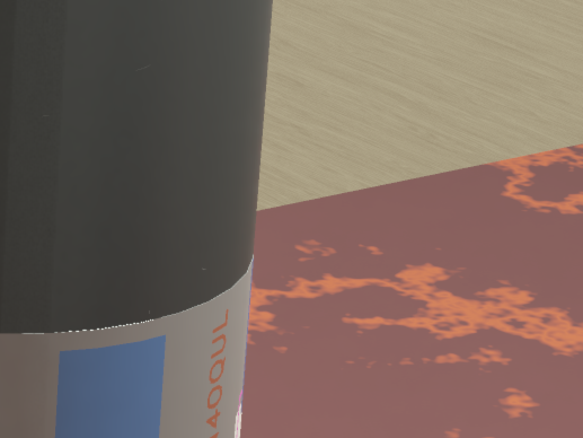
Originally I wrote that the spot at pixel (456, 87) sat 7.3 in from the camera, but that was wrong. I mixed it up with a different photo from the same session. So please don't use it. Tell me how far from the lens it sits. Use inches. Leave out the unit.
158.3

